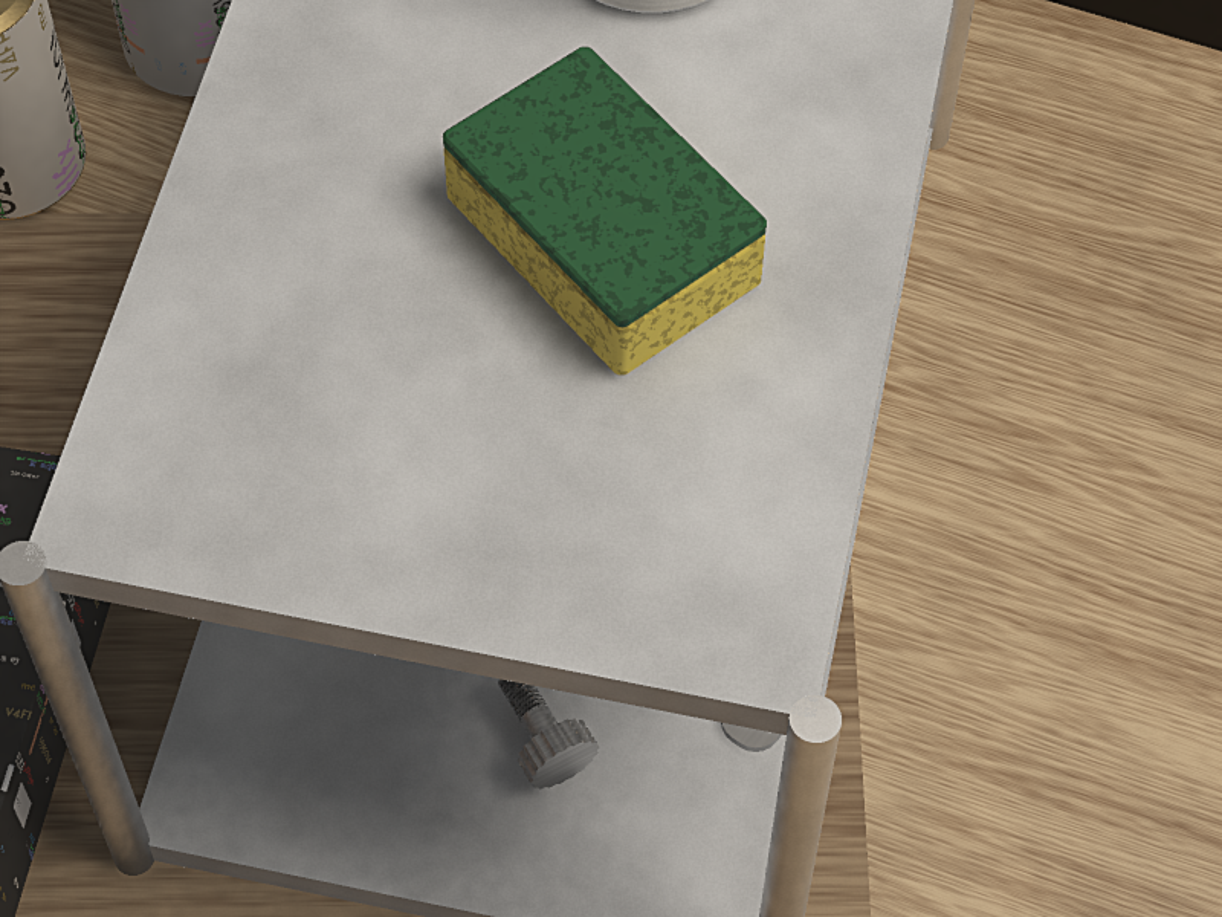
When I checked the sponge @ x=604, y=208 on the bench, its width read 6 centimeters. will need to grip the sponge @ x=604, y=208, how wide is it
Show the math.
Physical span ≈ 6.0 cm (your figure)
No estimate is needed, so the answer is 6.0 cm.
